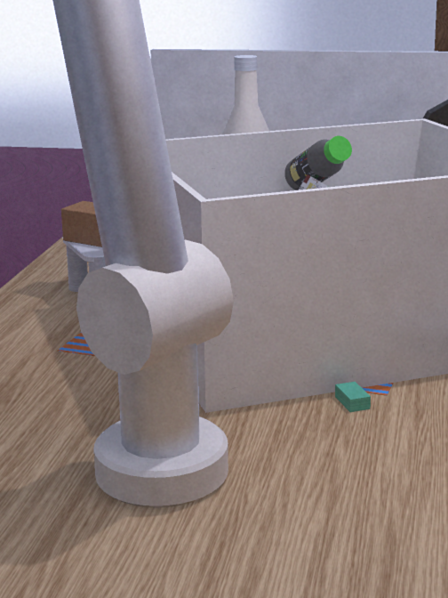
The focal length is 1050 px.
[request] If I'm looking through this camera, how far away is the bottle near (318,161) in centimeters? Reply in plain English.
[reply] I'd estimate 122.4cm.
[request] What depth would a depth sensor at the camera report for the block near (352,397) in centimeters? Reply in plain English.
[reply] Depth: 106cm.
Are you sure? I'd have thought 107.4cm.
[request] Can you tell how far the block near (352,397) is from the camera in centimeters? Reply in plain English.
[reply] Roughly 106cm from the viewpoint.
